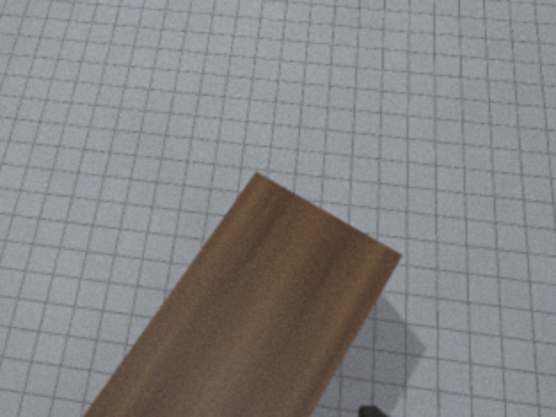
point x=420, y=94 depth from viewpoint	19 cm
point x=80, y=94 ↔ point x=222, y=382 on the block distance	11 cm
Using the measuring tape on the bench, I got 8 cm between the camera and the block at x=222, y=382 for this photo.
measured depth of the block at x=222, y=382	8 cm
